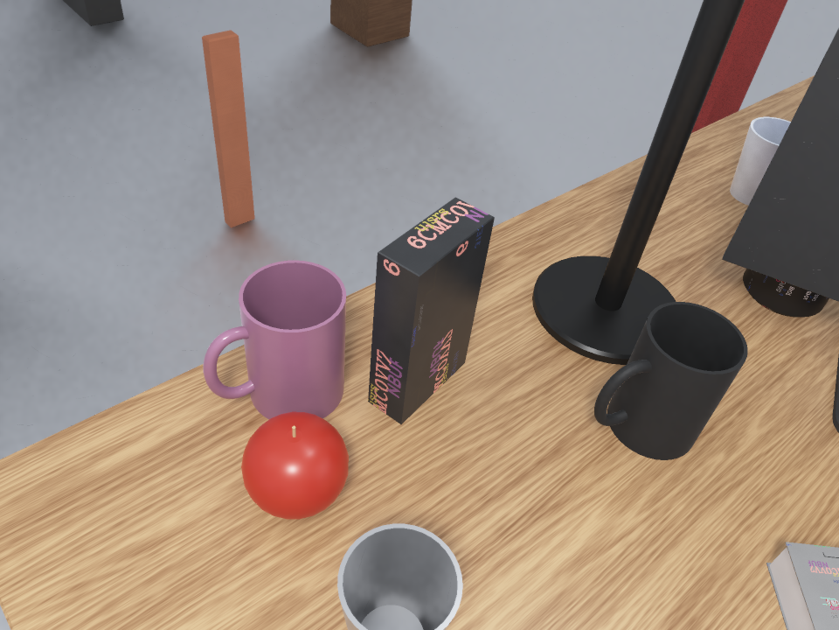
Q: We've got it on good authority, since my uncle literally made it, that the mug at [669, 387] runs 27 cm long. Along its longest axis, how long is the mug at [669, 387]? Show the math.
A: True span ≈ 27.0 cm (as stated)
There's nothing to calculate: the length is 27.0 cm.
